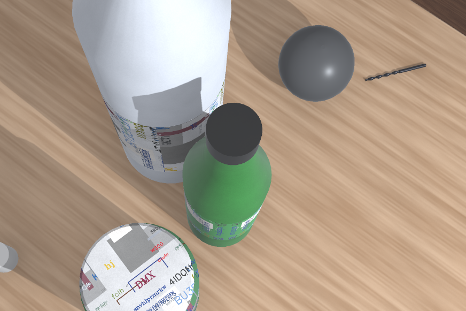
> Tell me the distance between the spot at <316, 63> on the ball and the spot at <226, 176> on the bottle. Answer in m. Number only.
0.198
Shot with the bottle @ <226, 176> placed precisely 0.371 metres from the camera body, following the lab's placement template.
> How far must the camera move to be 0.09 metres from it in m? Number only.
0.281
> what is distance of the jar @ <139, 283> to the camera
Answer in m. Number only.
0.418
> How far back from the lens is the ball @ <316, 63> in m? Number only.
0.527
